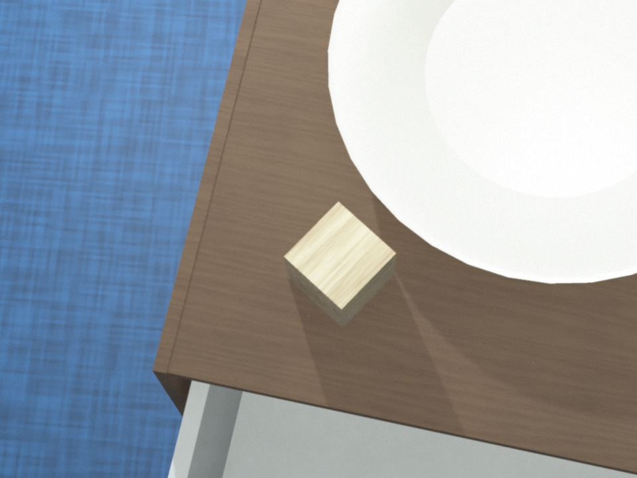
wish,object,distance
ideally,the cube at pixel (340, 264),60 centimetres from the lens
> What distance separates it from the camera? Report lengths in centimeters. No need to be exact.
The cube at pixel (340, 264) sits about 59 centimetres away.
